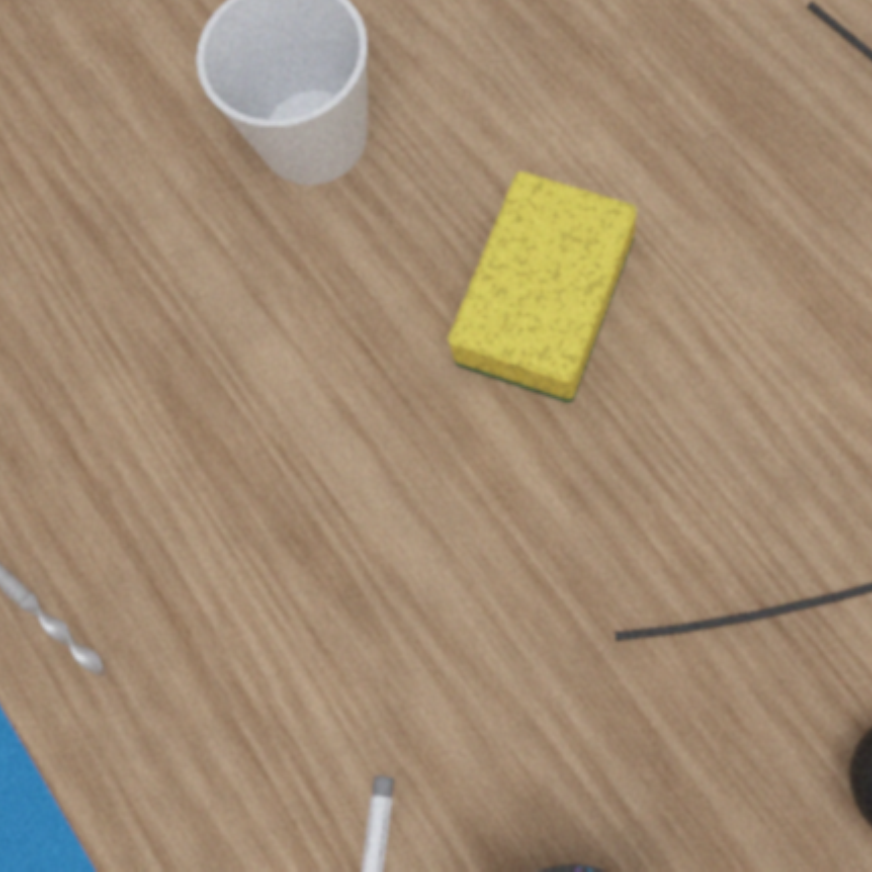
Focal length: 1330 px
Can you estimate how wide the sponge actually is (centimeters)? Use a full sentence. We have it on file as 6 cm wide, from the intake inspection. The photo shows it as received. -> The width of the sponge is 6 cm.
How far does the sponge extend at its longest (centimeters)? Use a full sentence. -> The span of the sponge along its longest direction is 9.2 cm.
